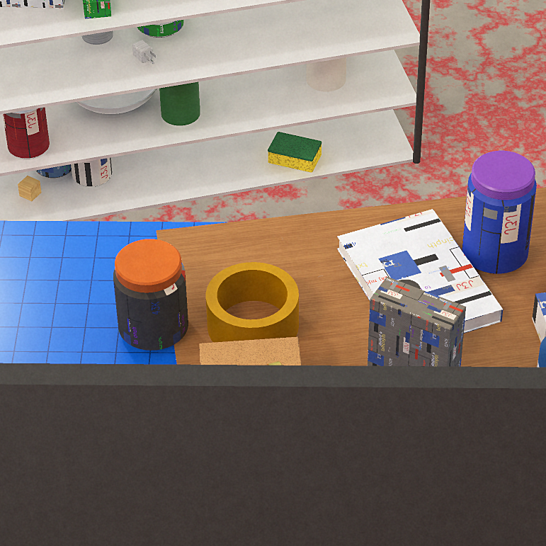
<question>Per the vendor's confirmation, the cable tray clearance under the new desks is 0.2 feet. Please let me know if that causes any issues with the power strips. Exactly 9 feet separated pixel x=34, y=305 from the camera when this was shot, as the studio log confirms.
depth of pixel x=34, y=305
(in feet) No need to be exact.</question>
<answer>9 feet.</answer>
